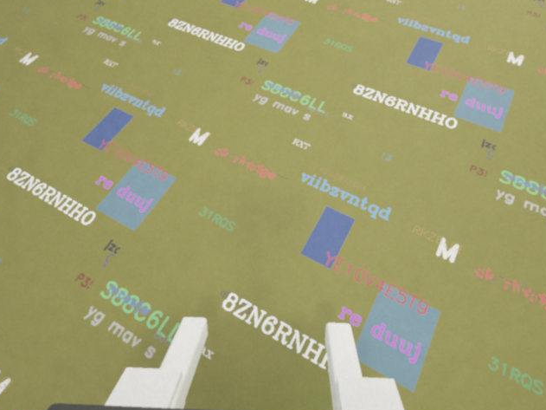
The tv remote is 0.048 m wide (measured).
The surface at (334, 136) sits 0.277 m from the camera.
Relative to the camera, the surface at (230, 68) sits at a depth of 0.321 m.
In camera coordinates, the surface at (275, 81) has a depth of 0.31 m.
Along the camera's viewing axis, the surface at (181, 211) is 0.256 m out.
